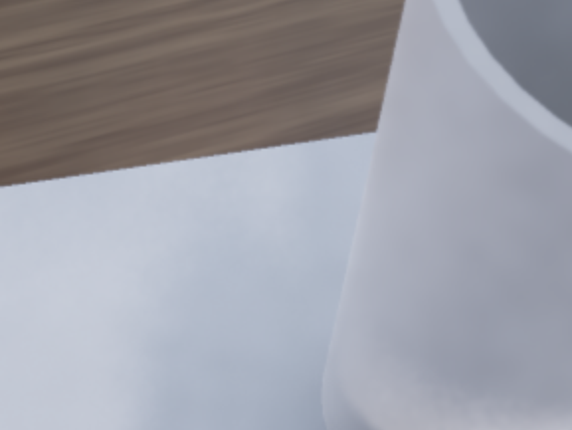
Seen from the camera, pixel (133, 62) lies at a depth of 0.262 m.
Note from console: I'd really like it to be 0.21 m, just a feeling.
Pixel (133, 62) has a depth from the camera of 0.262 m.
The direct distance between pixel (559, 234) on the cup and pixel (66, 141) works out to 0.14 m.
